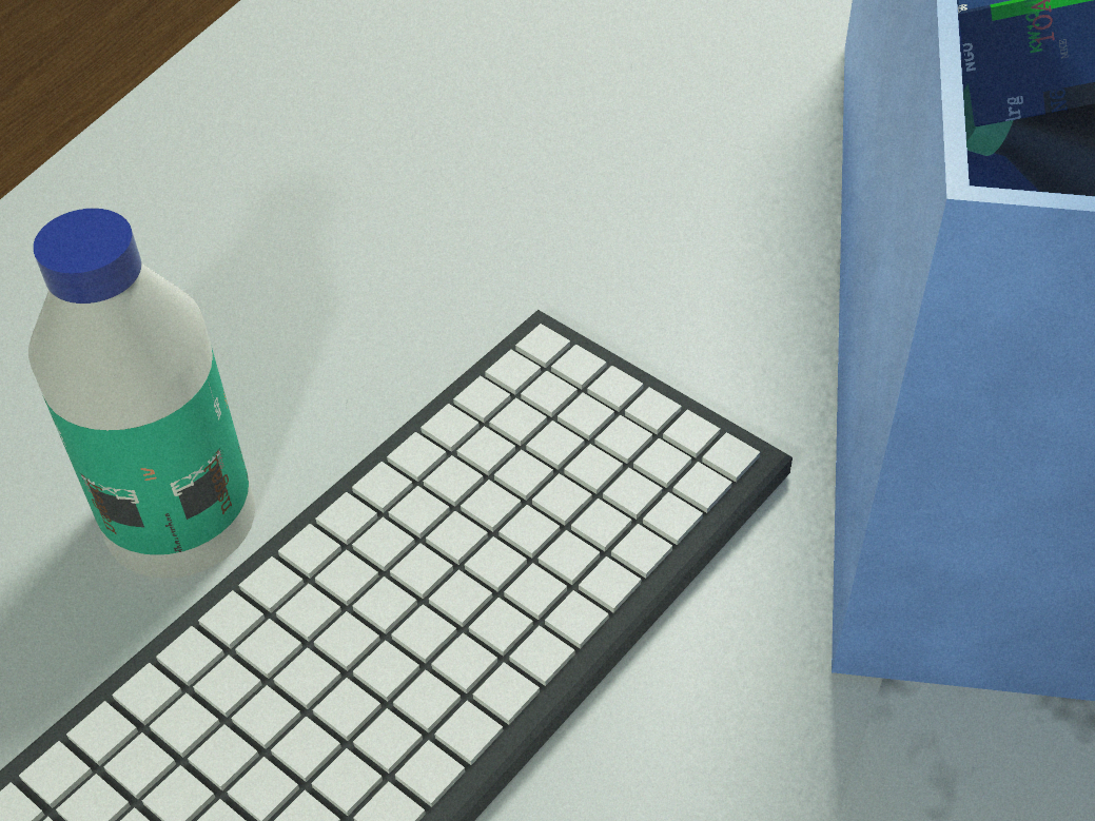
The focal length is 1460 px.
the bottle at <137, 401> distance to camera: 47.2 cm.
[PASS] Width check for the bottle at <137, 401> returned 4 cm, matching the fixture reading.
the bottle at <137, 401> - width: 4 cm.
